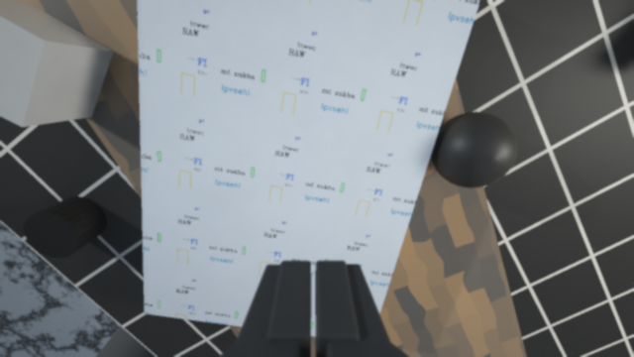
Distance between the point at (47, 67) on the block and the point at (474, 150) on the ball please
0.206 m.

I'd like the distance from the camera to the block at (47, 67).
0.128 m.

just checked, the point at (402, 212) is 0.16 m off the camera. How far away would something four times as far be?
0.64 m.

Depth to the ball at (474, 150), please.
0.137 m.

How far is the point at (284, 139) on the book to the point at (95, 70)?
0.112 m.

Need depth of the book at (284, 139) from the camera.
0.146 m.

